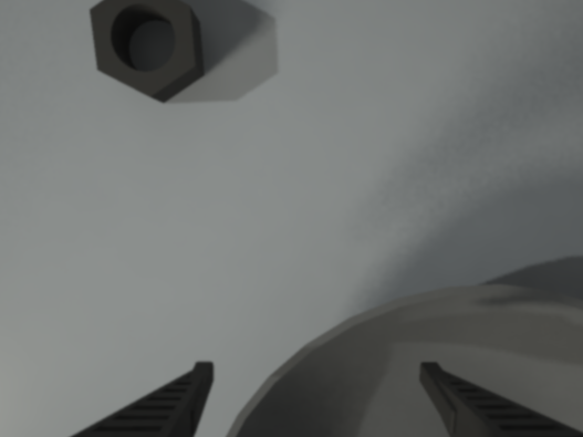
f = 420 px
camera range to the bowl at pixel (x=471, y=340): 16.4 cm
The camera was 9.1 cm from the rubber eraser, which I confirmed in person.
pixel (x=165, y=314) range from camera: 17 cm
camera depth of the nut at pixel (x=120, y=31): 14.5 cm
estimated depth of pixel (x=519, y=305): 14.3 cm
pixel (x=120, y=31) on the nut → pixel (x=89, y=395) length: 14.4 cm
